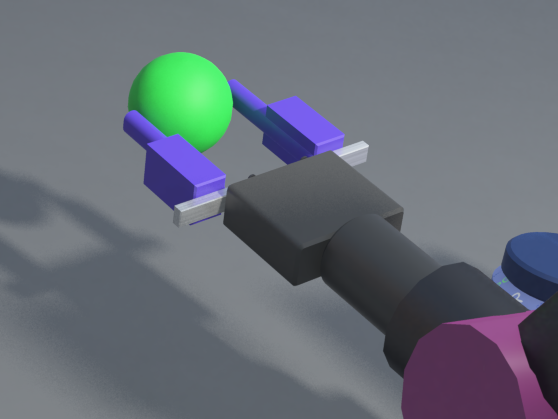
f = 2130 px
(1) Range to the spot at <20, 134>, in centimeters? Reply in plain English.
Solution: The depth is 140.6 cm.
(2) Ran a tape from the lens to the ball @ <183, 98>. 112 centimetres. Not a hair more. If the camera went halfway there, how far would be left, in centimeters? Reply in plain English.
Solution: That would be 56 cm.
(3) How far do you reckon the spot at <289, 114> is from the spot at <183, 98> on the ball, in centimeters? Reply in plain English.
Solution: It comes to 5.7 cm.
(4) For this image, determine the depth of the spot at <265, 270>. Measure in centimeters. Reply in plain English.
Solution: The depth is 127.9 cm.
